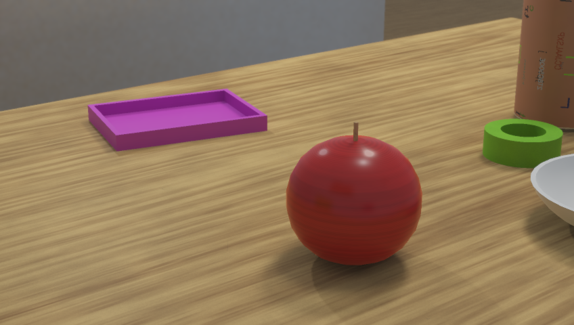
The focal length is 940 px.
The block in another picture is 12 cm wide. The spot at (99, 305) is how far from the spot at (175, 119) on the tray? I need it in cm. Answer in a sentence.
The direct distance between the spot at (175, 119) on the tray and the spot at (99, 305) works out to 30 cm.

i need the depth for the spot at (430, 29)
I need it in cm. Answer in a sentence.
The depth of the spot at (430, 29) is 428 cm.

